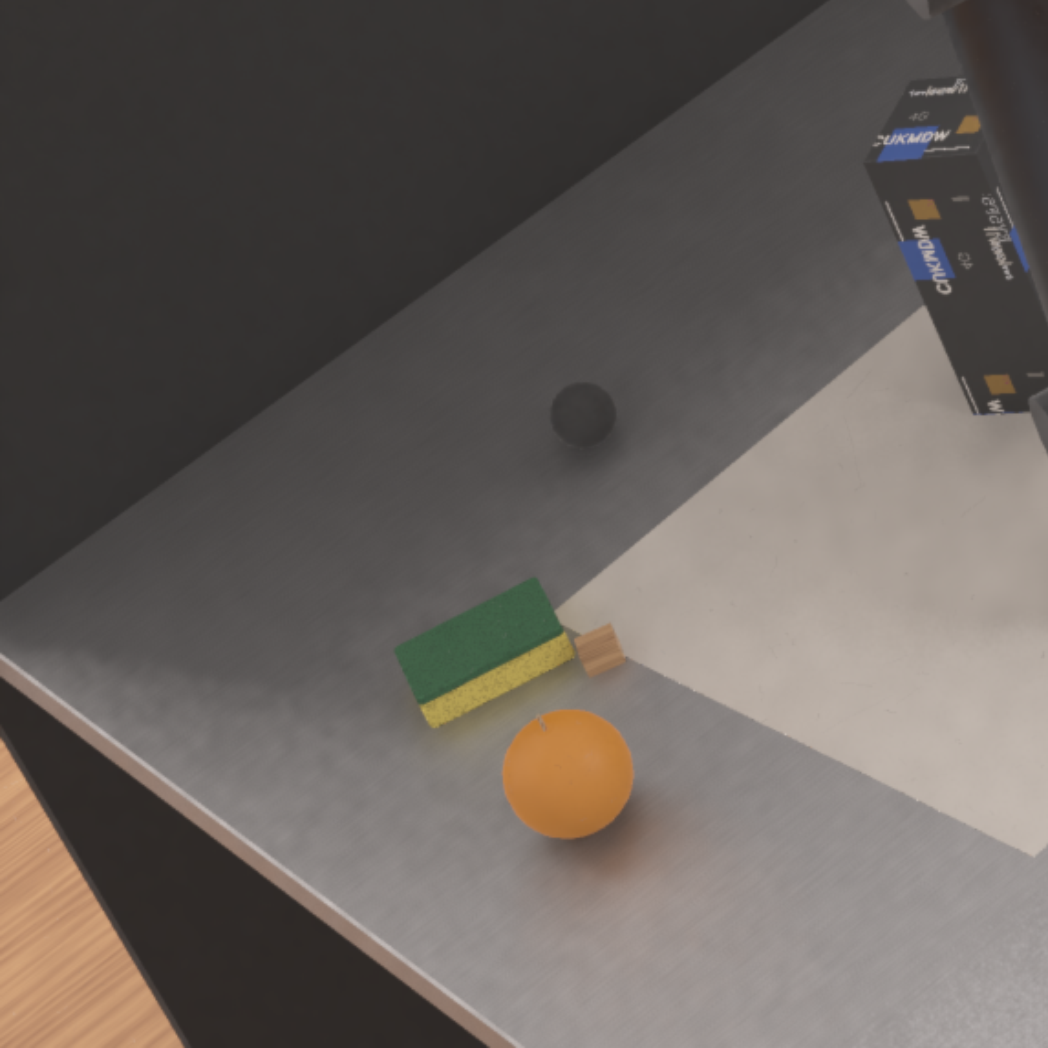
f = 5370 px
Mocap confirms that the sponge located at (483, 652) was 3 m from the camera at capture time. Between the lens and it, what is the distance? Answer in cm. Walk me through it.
Depth: about 300.0 cm (your figure)
No estimate is needed, so the answer is 300.0 cm.
